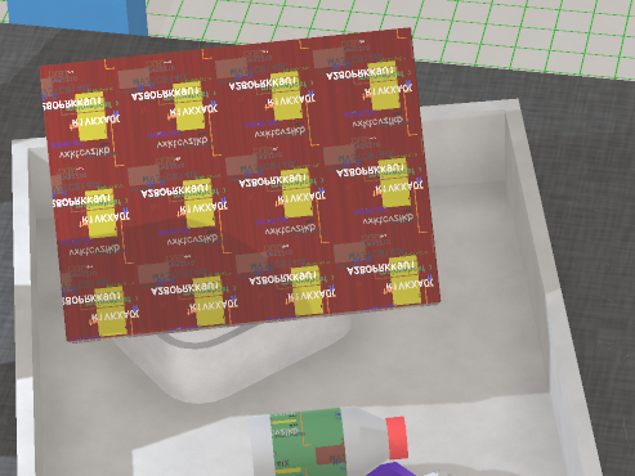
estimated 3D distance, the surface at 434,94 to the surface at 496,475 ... 0.46 metres
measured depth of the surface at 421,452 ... 2.32 metres
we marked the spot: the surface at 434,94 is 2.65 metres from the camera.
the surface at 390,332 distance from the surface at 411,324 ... 0.02 metres
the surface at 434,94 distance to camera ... 2.65 metres
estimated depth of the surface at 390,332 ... 2.42 metres
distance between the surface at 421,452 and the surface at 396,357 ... 0.1 metres
